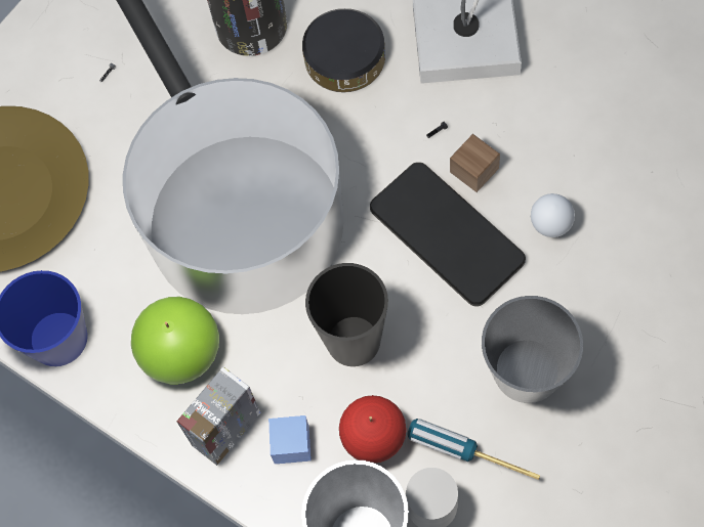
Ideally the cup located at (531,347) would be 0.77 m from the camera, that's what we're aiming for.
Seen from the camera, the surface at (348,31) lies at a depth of 1.43 m.
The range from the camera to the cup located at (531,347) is 1.33 m.
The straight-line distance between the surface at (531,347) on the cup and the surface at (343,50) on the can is 0.36 m.
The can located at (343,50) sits 1.42 m from the camera.
